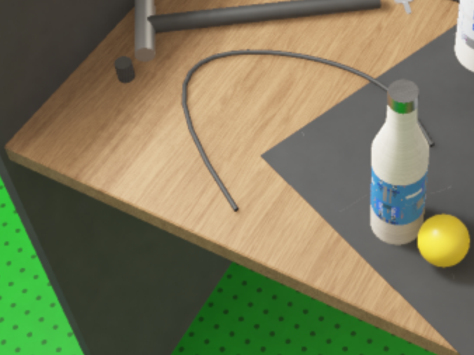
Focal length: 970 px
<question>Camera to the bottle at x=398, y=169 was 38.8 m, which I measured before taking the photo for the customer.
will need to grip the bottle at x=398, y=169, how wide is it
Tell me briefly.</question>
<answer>Roughly 2.2 inches.</answer>
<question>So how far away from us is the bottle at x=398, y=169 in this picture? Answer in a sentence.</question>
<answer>It looks closer to 38.8 inches, so I'd double-check that 38.8 m.</answer>
